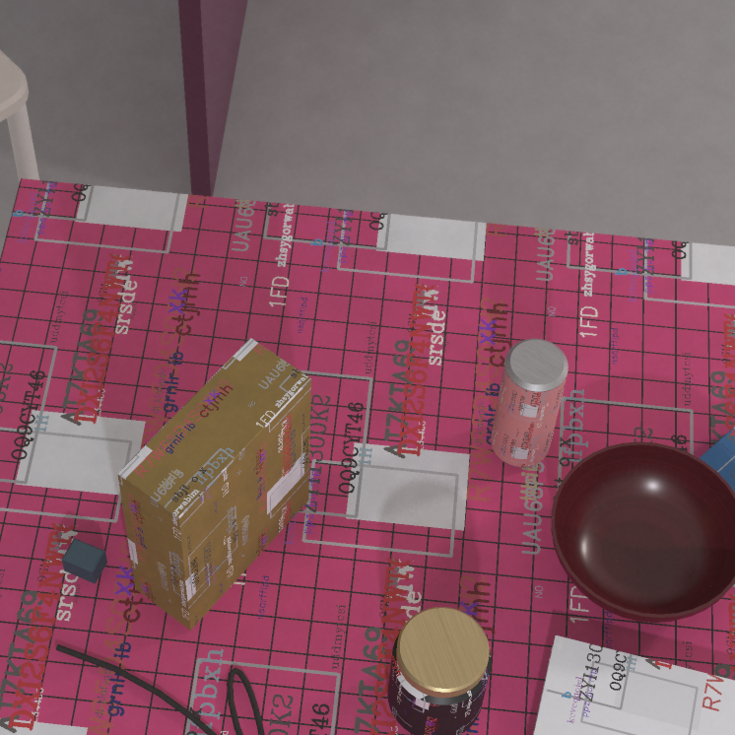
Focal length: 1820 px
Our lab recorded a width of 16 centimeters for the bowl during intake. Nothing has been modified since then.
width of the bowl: 16 centimeters
